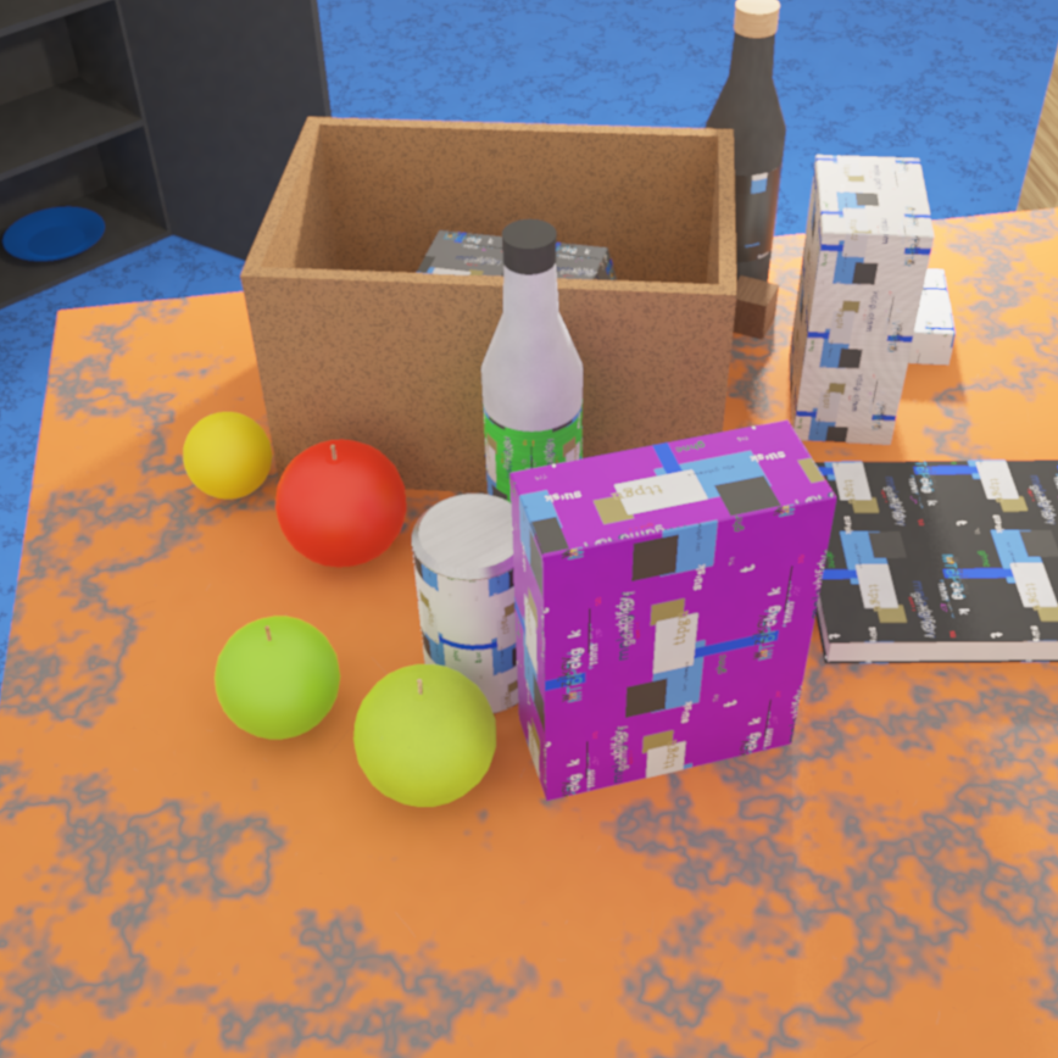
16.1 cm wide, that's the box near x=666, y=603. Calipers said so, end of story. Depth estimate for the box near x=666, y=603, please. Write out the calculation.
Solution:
Real size = 16.1 cm, as given
Edges: (515, 639), (820, 581)
Apparent size = √((820 - 515)² + (639 - 581)²) = 310 px
Focal length ≈ 1400 px
Depth = focal length · real size / apparent size = 1400 · 16.1 / 310 = 72.7 cm
